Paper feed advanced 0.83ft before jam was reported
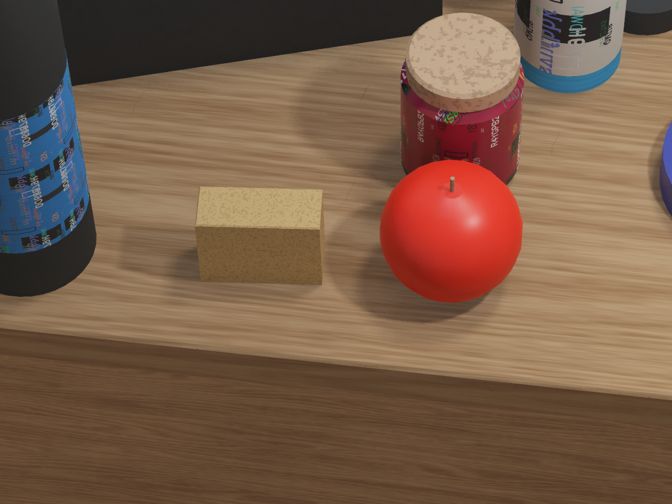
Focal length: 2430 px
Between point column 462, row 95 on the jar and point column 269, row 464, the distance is 3.2ft.
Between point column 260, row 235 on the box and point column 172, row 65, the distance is 0.6ft.
